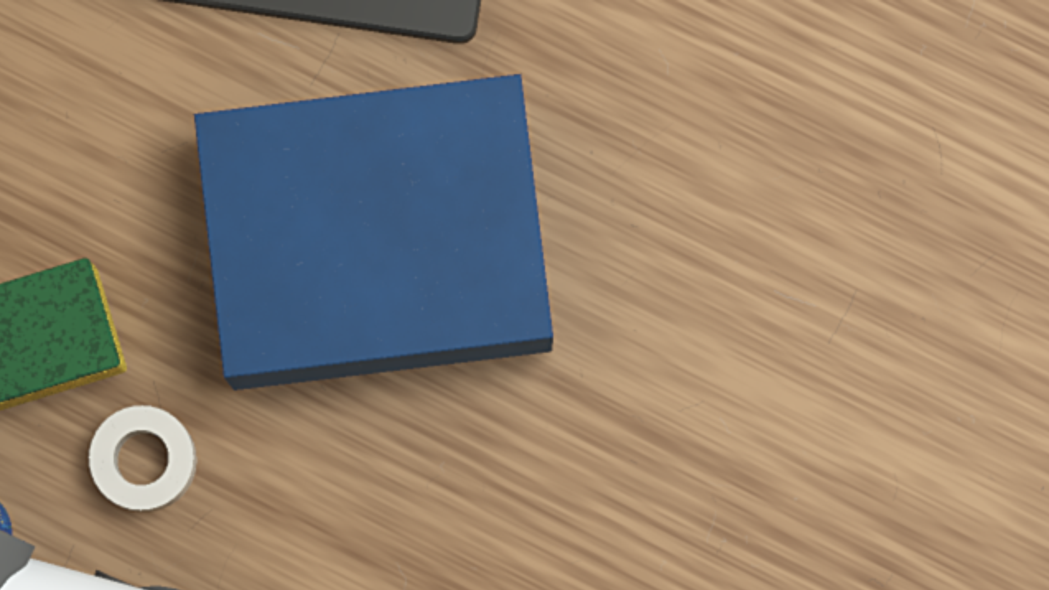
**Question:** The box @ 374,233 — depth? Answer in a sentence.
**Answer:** The box @ 374,233 is at a depth of 170 centimetres.

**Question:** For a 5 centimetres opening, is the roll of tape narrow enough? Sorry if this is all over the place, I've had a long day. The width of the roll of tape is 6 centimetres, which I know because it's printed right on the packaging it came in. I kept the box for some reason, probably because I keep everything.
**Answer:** No

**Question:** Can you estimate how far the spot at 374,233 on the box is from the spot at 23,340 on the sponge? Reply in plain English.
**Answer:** Straight-line distance, the spot at 23,340 on the sponge to the spot at 374,233 on the box: 20 centimetres.

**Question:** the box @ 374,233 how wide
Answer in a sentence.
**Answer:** For the box @ 374,233, the width is 18 centimetres.

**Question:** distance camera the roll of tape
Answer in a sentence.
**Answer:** Relative to the camera, the roll of tape sits at a depth of 170 centimetres.

